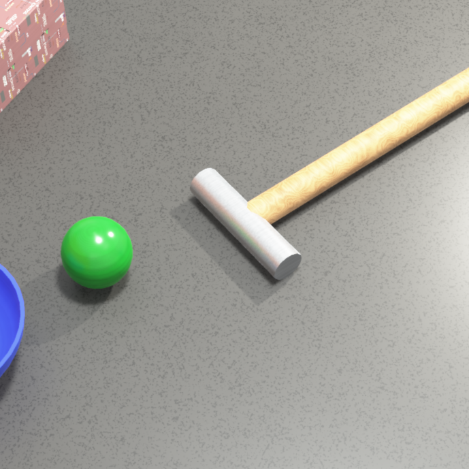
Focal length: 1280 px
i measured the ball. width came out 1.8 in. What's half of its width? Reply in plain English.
It works out to 0.9 in.
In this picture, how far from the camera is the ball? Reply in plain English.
That's 31.8 in.
